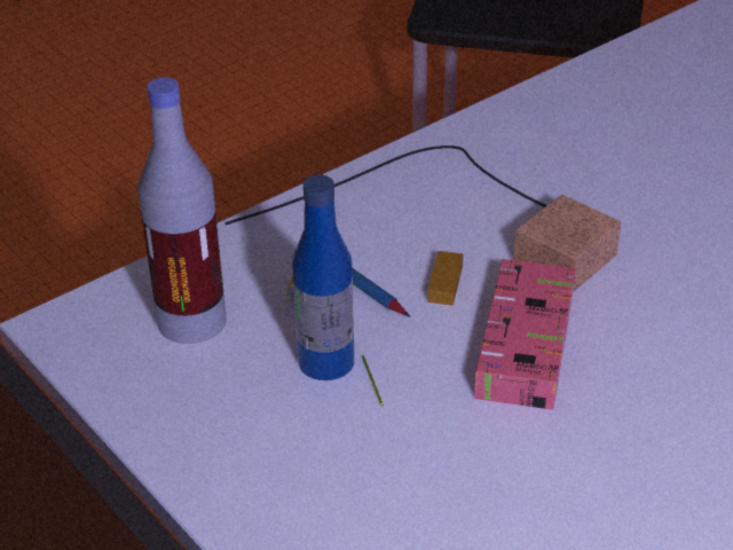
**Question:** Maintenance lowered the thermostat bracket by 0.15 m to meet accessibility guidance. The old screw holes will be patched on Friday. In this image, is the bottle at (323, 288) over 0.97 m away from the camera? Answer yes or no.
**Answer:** Yes

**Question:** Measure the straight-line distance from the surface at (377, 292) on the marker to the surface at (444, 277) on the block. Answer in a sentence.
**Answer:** The Euclidean distance from the surface at (377, 292) on the marker to the surface at (444, 277) on the block measures 0.08 m.

